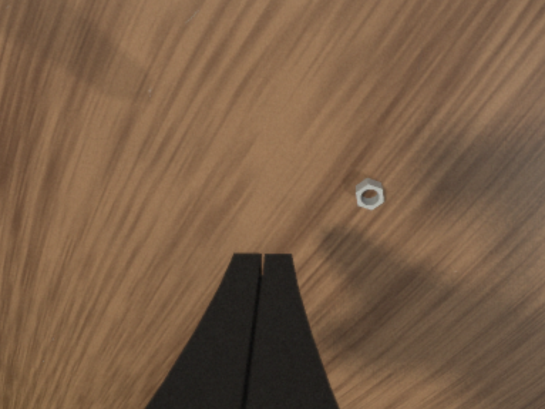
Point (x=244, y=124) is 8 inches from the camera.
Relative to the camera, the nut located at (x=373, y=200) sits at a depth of 8 inches.
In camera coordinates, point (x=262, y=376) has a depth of 4 inches.
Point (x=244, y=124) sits 8 inches from the camera.
